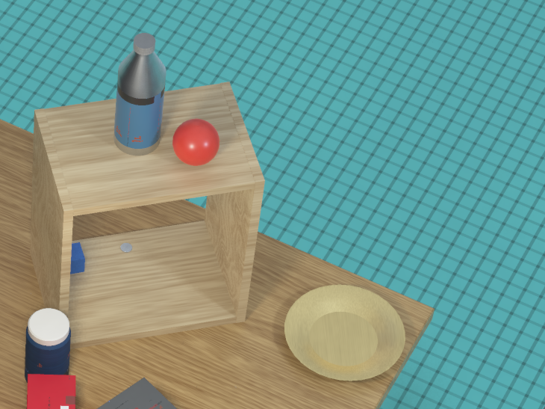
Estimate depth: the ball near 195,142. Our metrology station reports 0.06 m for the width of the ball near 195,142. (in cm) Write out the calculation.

Physical size ≈ 6.0 cm (your figure)
Edges: (172, 142), (219, 142)
Size in the image = 219 − 172 = 47 px
Focal length ≈ 2470 px
Distance = focal length × physical size ÷ size in the image = 2470 × 6.0 ÷ 47 = 315.3 cm
